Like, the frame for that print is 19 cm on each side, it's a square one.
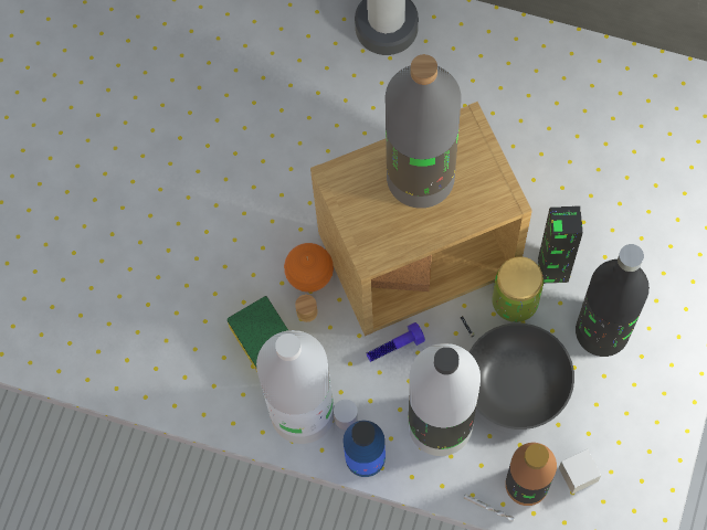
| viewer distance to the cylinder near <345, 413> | 219 cm |
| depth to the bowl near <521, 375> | 224 cm |
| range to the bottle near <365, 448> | 210 cm |
